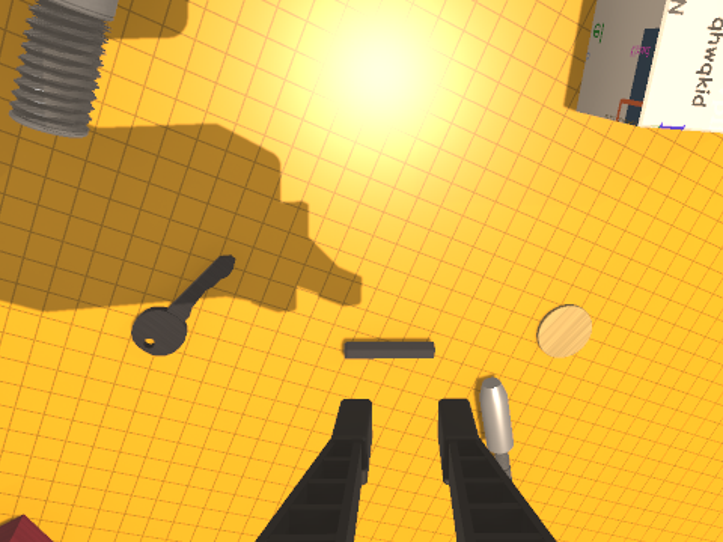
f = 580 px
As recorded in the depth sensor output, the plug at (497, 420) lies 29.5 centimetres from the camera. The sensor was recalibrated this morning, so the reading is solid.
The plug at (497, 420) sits 29.5 centimetres from the camera.
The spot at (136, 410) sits 27.9 centimetres from the camera.
